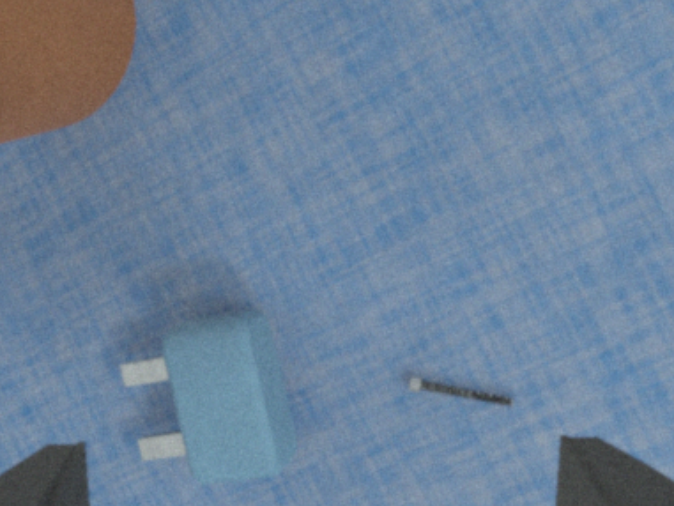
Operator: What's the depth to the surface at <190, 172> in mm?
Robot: 253
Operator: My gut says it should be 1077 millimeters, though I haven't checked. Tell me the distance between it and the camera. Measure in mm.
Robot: 253
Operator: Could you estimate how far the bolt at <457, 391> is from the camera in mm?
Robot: 236
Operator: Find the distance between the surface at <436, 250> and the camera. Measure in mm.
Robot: 237
